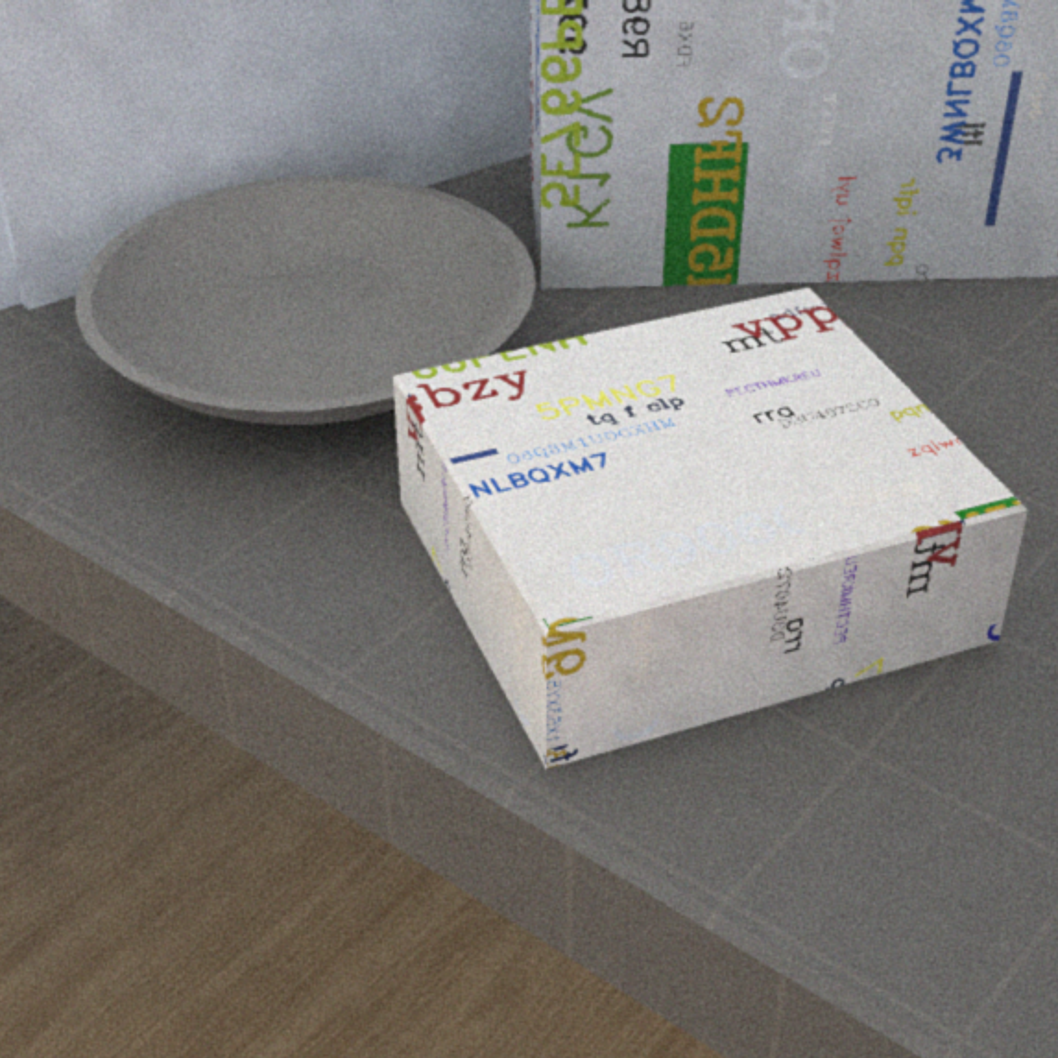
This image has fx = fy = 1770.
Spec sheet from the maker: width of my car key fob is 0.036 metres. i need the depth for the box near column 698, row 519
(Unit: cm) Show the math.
Actual size ≈ 8.7 cm
Edges: (444, 579), (954, 435)
Apparent size = √((954 - 444)² + (579 - 435)²) = 530 px
Depth = focal length × actual size / apparent size = 1770 × 8.7 / 530 = 29.1 cm
